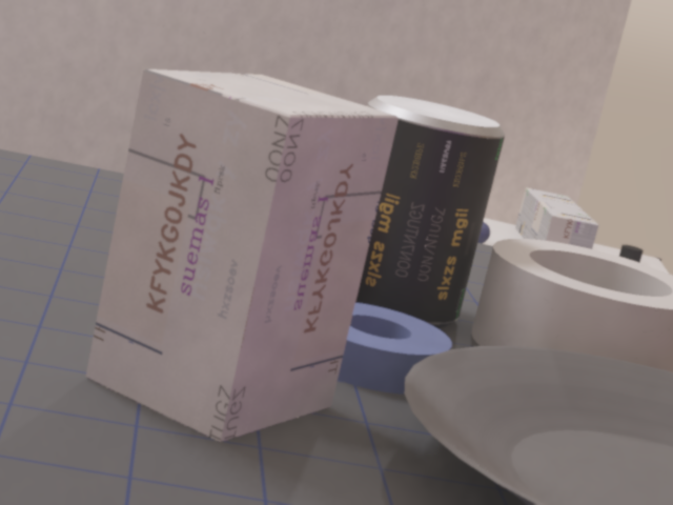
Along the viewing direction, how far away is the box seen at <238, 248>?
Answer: roughly 49.7 cm
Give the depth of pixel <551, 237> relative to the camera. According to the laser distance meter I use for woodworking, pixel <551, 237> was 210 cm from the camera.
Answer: 210 cm
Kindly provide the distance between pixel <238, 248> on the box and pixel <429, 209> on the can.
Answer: roughly 22.5 cm
